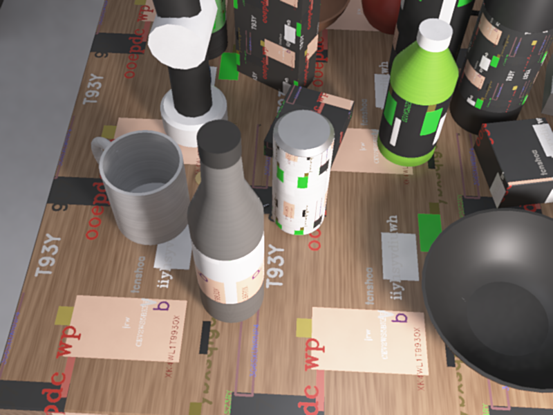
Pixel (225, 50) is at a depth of 83.7 centimeters.
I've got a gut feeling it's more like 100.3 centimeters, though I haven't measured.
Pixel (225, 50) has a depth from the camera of 83.7 centimeters.
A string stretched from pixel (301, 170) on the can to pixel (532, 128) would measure 28 centimeters.
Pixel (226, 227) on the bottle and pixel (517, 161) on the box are 34.1 centimeters apart.
